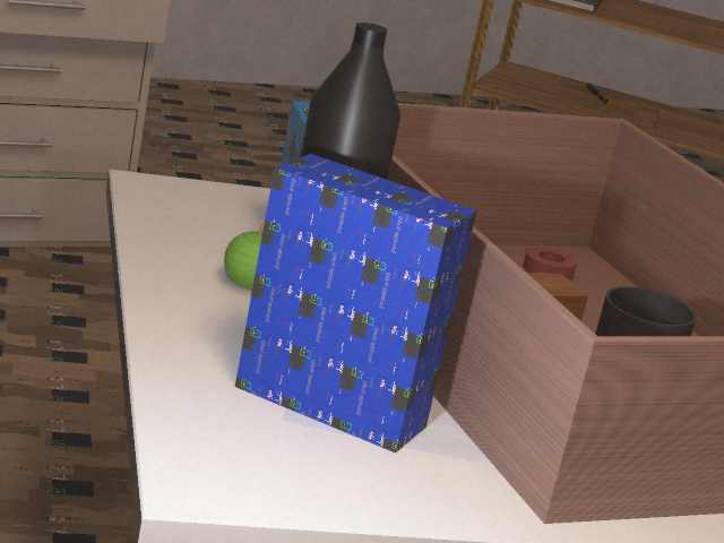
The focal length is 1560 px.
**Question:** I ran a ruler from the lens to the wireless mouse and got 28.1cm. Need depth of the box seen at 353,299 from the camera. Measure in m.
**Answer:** about 1.34 m

